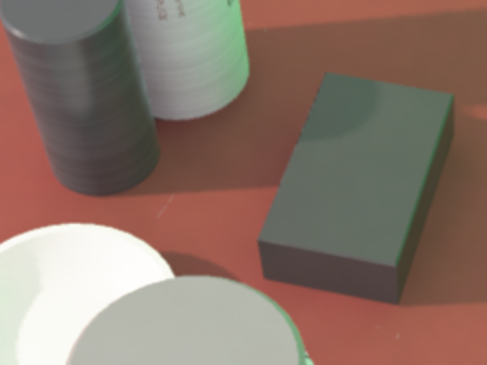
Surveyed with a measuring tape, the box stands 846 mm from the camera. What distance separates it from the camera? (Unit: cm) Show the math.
Distance from the camera ≈ 84.6 cm (given)
So the depth is 84.6 cm.
